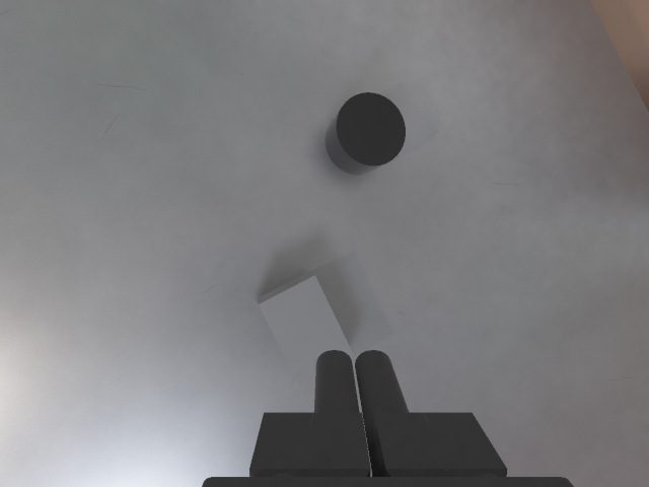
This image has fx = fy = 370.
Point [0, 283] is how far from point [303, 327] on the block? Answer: That's roughly 15.5 centimetres.
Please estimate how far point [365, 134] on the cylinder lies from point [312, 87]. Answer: They're about 5 centimetres apart.
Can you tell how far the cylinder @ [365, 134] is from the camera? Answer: 20.6 centimetres from the camera.
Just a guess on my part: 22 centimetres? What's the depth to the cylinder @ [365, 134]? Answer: 20.6 centimetres from the camera.
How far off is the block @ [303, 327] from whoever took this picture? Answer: I'd say 19.9 centimetres.
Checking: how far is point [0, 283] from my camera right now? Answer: 18.6 centimetres.
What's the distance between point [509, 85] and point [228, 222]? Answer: roughly 21.6 centimetres
